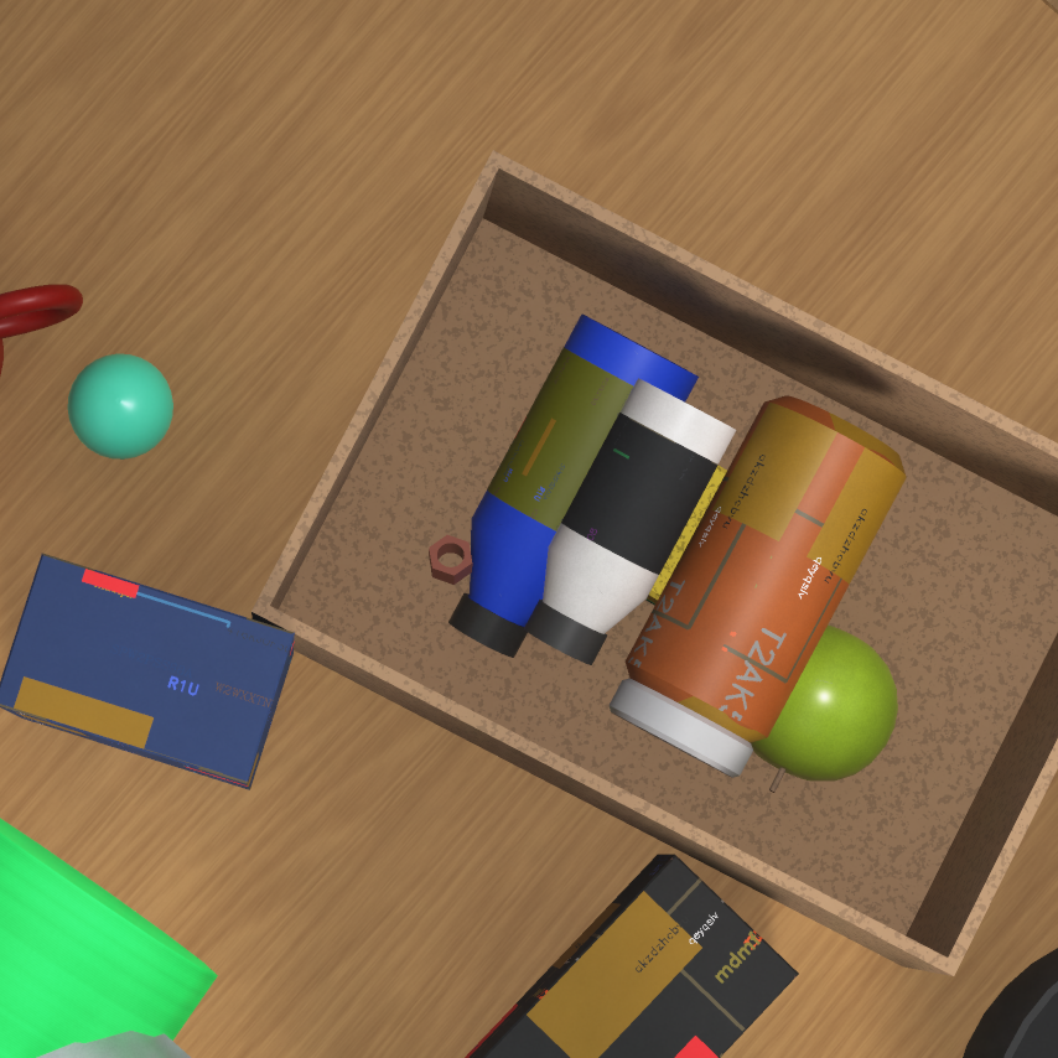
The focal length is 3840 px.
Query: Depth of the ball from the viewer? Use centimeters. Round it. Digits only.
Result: 154
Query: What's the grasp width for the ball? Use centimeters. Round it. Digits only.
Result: 4
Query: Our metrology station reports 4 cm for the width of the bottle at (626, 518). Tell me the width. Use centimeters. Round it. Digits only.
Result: 4
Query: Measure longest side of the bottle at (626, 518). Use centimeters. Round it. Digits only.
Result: 10
